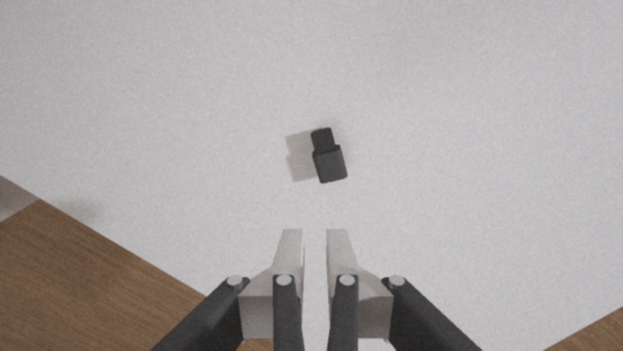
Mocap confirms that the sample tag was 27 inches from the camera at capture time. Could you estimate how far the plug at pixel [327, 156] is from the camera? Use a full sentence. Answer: Along the camera's viewing axis, the plug at pixel [327, 156] is 8.2 inches out.
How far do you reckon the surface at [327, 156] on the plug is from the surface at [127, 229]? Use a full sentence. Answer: A straight line from the surface at [327, 156] on the plug to the surface at [127, 229] would be 7 inches long.
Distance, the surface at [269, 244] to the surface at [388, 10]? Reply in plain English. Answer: Straight-line distance, the surface at [269, 244] to the surface at [388, 10]: 7.5 inches.
